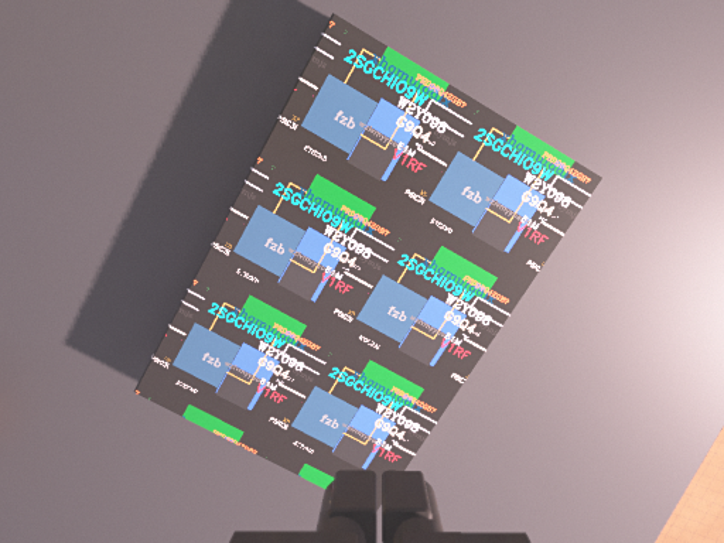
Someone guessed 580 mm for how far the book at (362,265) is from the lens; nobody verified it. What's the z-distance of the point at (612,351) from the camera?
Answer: 338 mm
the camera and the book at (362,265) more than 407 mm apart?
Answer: no
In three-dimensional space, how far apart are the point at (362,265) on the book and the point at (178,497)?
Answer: 181 mm
